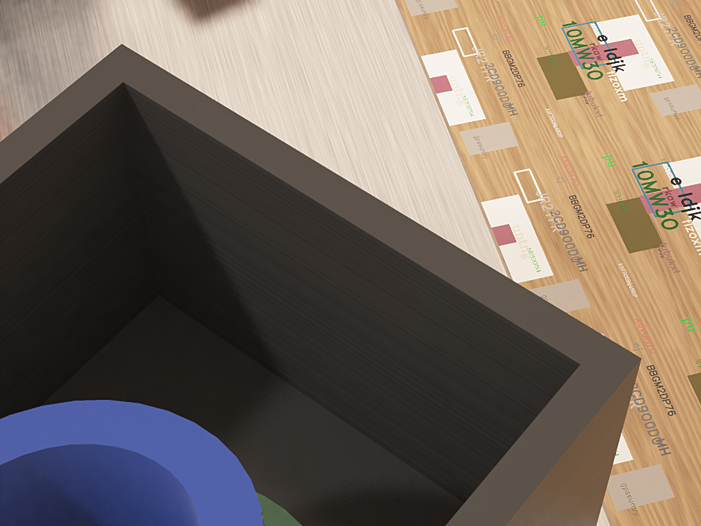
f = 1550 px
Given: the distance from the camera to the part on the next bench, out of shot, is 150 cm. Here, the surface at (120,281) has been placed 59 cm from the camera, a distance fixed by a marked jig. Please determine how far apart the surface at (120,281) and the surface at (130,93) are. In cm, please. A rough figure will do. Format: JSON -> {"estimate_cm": 9}
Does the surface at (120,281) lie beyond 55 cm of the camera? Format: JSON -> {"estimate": true}
